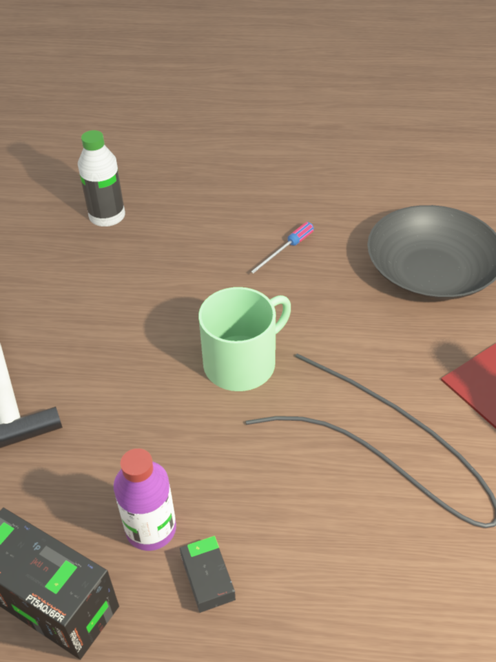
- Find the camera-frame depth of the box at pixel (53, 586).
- 73.2 cm.
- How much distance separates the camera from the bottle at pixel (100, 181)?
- 113.3 cm.
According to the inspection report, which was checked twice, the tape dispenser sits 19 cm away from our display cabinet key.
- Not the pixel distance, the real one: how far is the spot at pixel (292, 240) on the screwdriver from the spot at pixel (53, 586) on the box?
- 59.8 cm.
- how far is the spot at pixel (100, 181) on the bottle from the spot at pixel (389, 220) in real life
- 41 cm.
